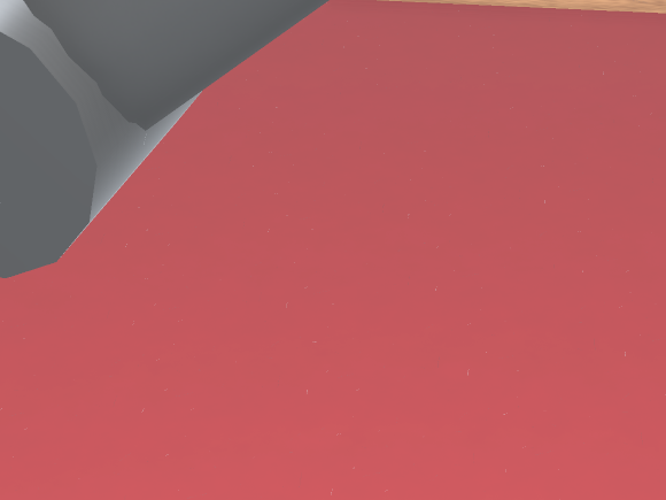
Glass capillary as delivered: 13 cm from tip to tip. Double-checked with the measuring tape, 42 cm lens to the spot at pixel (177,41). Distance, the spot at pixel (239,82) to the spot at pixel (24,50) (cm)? I get 257.2 centimeters.
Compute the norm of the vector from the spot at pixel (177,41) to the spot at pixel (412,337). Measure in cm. It comes to 188.9 centimeters.
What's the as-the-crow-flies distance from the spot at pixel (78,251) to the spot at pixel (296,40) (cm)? I get 76.2 centimeters.
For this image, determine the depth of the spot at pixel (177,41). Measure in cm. According to the information above, 42 centimeters.
